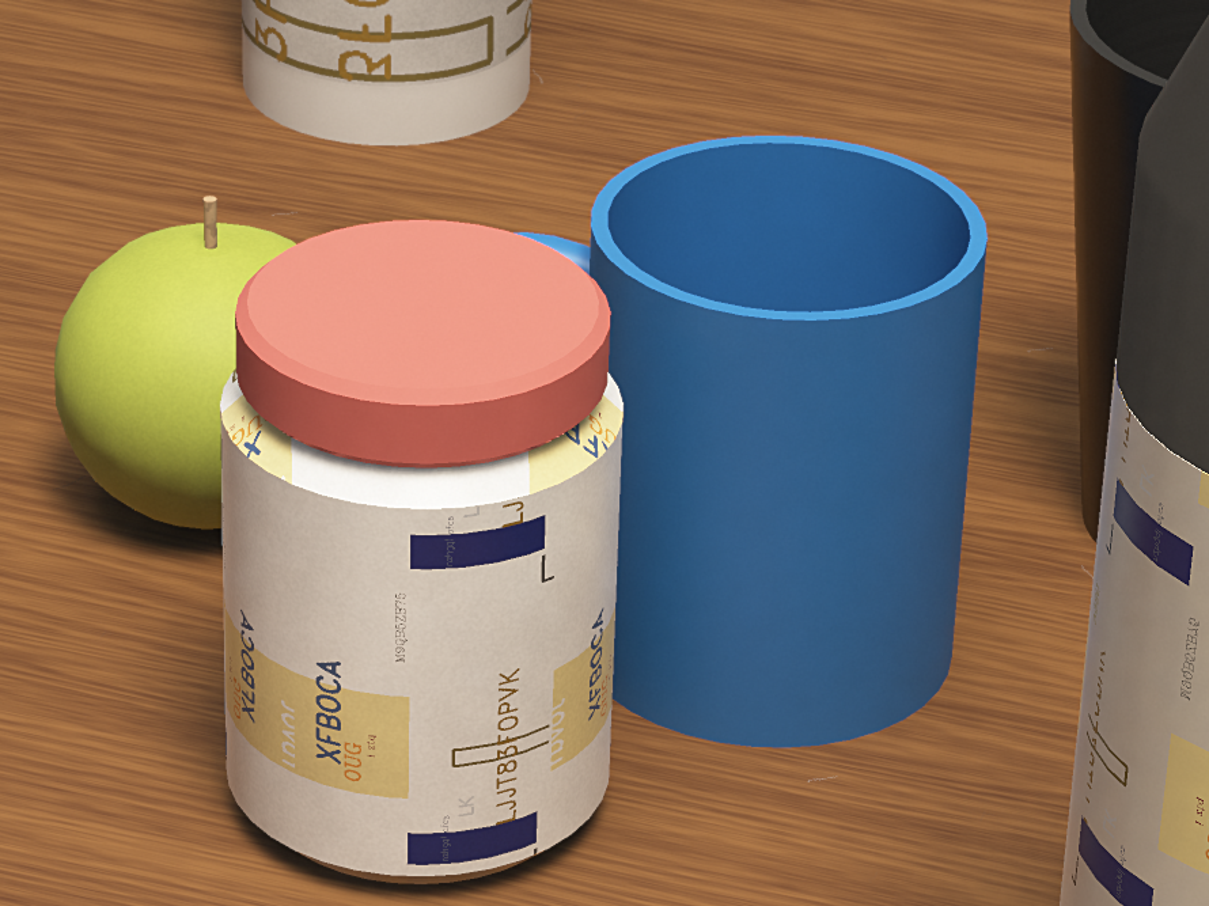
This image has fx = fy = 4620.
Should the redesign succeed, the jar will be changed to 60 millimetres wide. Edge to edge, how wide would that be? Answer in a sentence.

That'd be about 67 millimetres.

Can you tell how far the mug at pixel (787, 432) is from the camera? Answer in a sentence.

It's roughly 810 millimetres from the lens.

